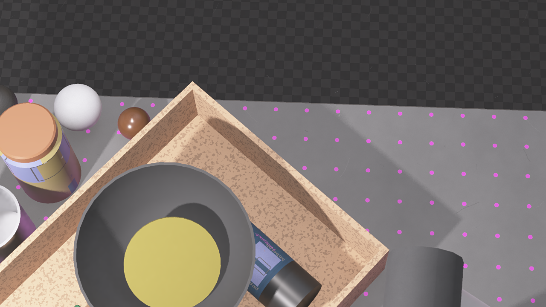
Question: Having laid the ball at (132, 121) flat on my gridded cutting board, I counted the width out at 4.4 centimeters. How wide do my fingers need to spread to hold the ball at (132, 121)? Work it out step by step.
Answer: Actual size = 4.4 cm, as given
Answer: 4.4 cm
